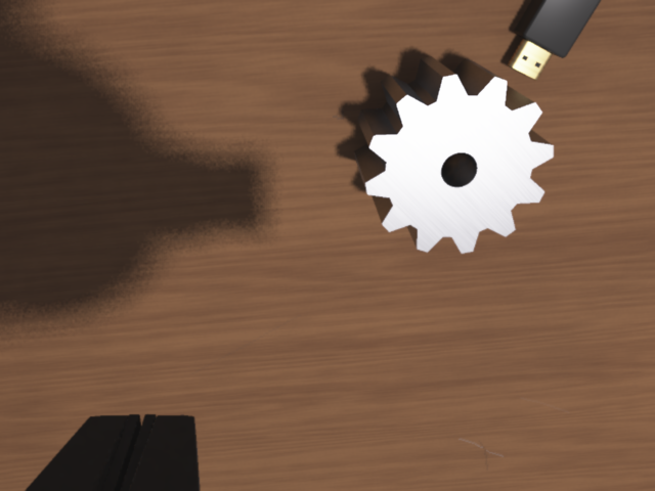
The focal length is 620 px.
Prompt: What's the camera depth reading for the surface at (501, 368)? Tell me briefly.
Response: 0.192 metres.

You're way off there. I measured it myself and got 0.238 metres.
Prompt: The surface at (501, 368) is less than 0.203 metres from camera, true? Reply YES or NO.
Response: NO

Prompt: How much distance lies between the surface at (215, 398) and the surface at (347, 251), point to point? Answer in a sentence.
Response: It comes to 0.078 metres.

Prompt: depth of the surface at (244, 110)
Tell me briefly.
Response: 0.188 metres.

